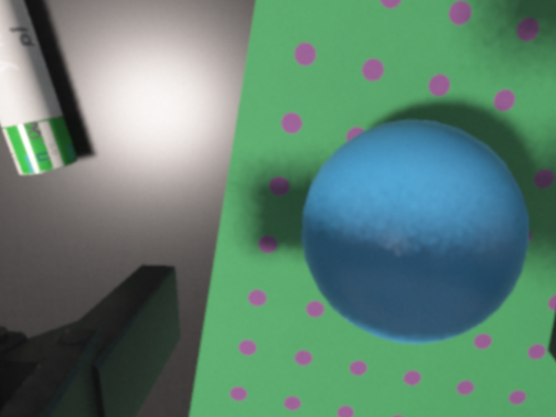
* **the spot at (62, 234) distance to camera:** 0.188 m.
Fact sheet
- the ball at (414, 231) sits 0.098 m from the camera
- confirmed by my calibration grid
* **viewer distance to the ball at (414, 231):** 0.098 m.
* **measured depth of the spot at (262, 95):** 0.151 m.
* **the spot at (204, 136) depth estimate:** 0.159 m.
